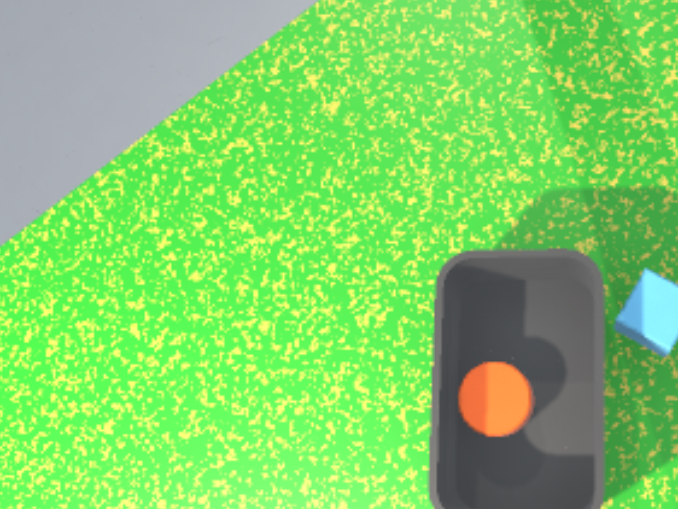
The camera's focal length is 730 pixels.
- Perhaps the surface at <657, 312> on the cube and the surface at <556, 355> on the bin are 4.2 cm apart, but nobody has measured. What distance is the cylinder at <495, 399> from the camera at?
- ~39 cm
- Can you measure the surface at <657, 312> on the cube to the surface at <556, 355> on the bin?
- ~6.7 cm
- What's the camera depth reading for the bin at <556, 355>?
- ~40.8 cm
